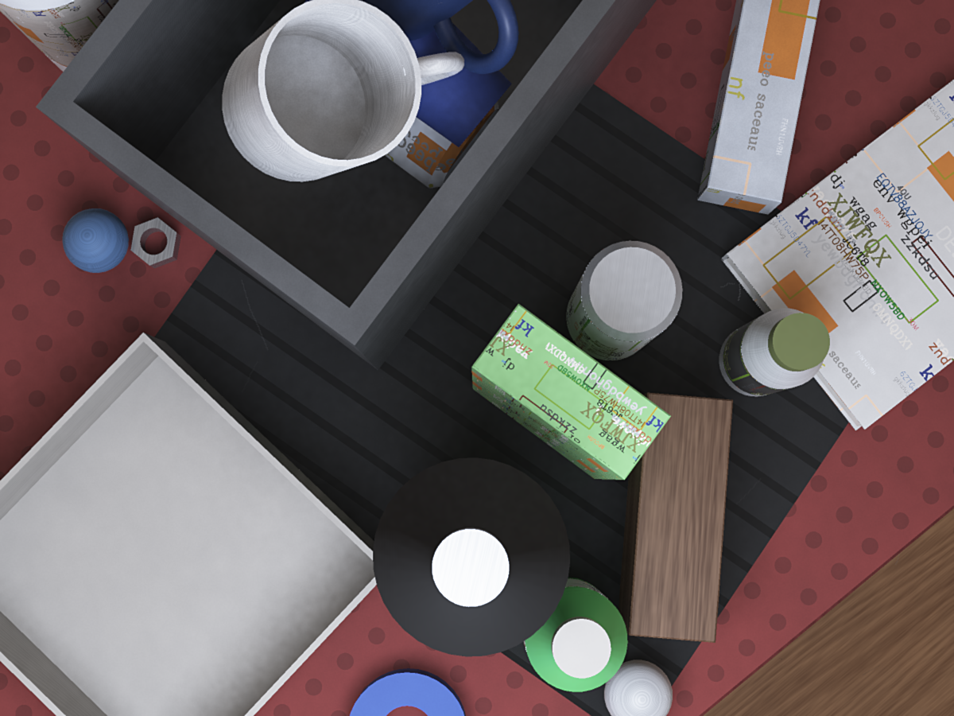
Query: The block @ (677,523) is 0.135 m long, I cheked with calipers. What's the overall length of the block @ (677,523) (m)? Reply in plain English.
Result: The overall length of the block @ (677,523) works out to 0.135 m.
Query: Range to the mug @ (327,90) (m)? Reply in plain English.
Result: Along the camera's viewing axis, the mug @ (327,90) is 0.782 m out.
